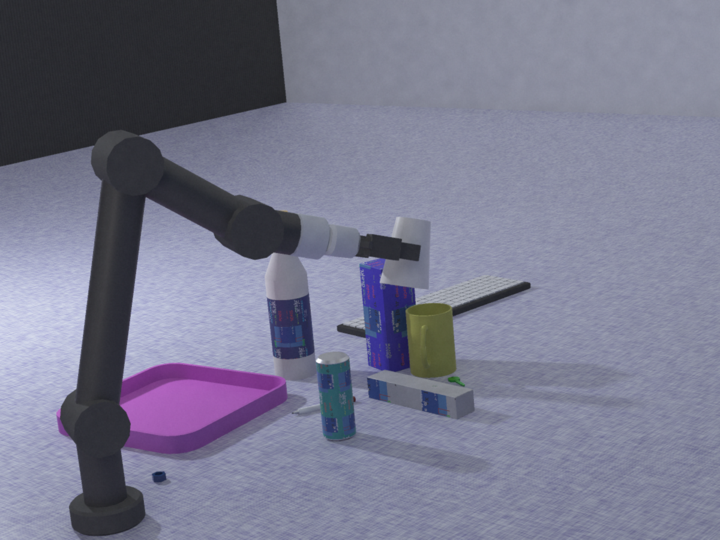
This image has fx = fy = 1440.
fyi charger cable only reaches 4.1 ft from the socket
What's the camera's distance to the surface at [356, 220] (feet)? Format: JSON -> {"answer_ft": 12.6}
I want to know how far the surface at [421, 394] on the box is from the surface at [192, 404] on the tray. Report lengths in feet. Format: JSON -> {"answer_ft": 1.4}
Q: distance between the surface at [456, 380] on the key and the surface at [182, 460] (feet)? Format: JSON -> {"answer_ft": 1.7}
